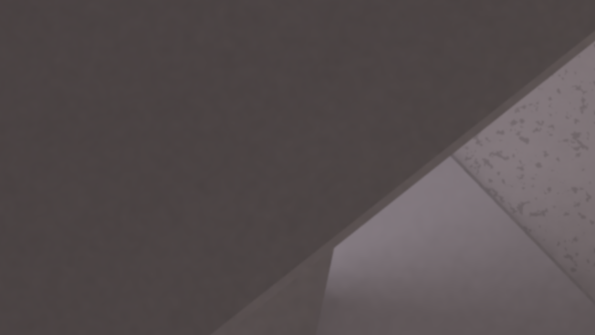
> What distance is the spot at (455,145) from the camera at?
I'd say 0.508 m.
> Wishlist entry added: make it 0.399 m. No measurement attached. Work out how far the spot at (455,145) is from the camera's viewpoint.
Maybe 0.508 m.
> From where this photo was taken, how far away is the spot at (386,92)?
Looks like 0.426 m.
